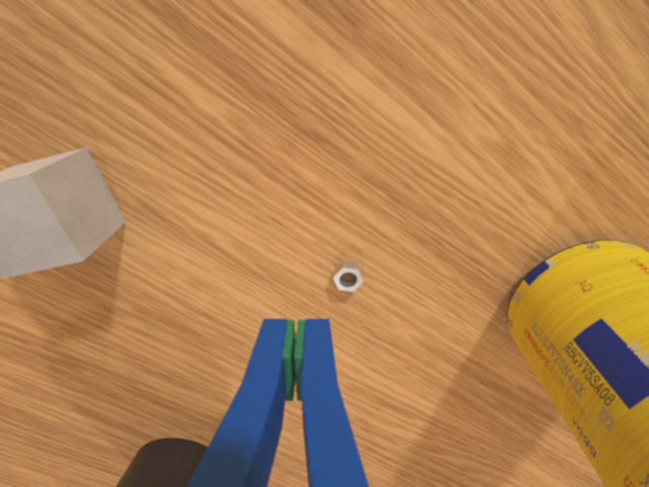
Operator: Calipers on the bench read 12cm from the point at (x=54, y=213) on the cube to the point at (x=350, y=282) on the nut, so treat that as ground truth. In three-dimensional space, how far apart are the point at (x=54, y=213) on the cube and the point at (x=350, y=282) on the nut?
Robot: 12cm
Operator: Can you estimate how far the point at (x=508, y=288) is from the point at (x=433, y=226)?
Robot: 5.3cm
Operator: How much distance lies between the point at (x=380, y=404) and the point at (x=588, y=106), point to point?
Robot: 18.1cm
